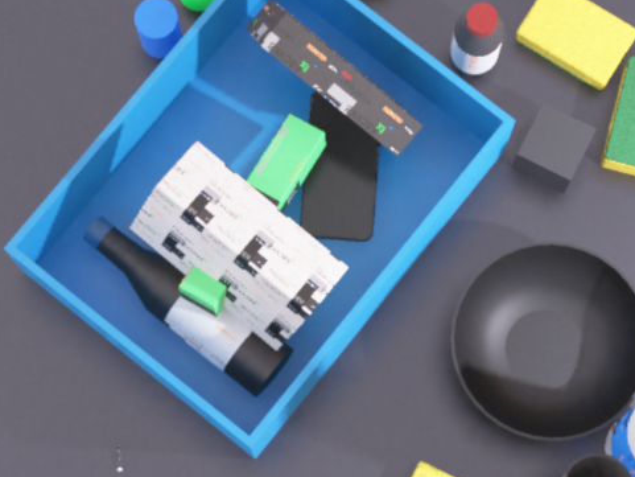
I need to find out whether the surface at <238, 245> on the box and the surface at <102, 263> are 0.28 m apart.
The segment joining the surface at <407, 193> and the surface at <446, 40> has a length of 0.17 m.
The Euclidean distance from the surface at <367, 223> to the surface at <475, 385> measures 0.2 m.
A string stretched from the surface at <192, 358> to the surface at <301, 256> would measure 0.19 m.
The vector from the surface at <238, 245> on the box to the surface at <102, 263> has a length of 0.21 m.
